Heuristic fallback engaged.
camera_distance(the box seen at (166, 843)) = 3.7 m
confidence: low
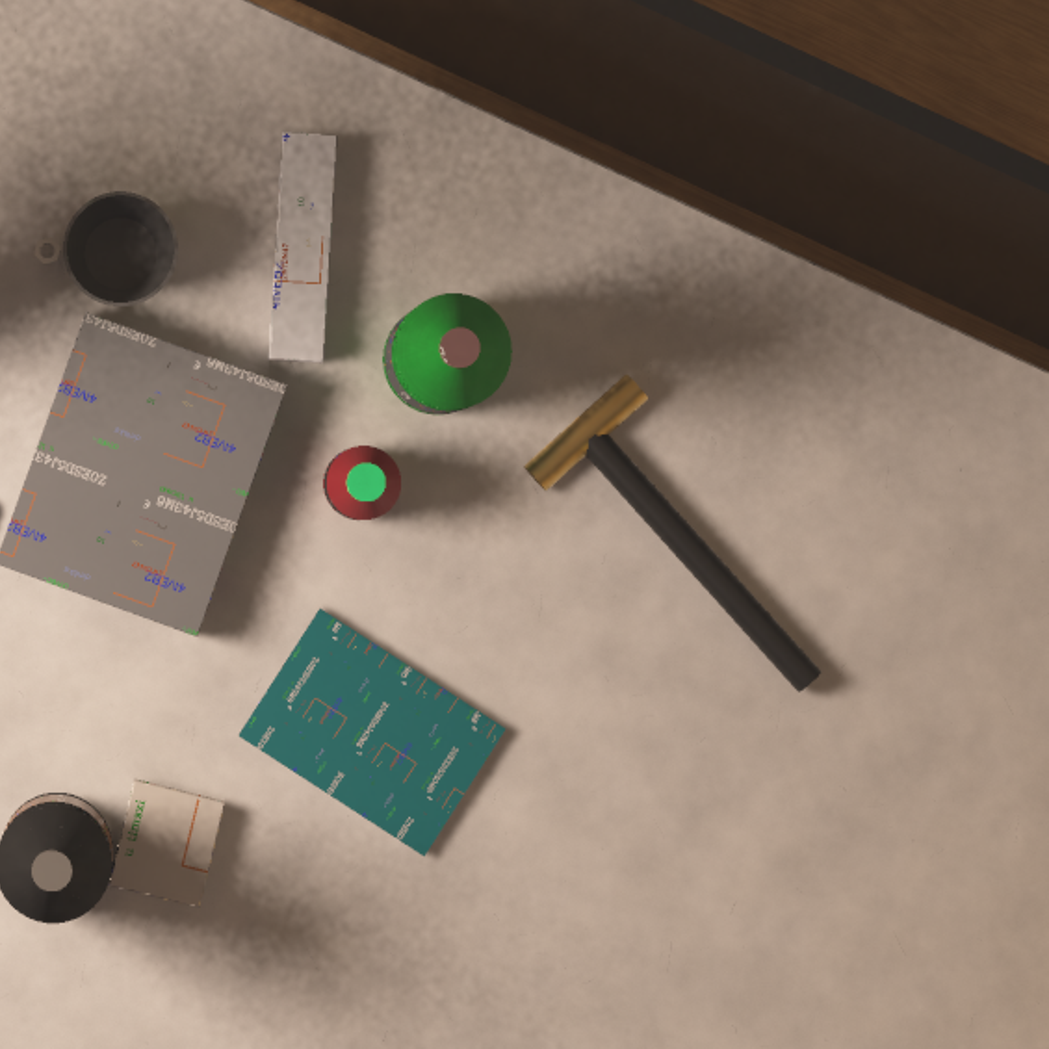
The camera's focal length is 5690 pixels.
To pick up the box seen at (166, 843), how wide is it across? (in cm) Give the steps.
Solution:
Depth ≈ 449.9 cm
Endpoints: (121, 832), (211, 854)
Size in pixels = √((211 - 121)² + (854 - 832)²) = 93 px
Actual size = depth × size in pixels / focal length = 449.9 × 93 / 5690 = 7.4 cm
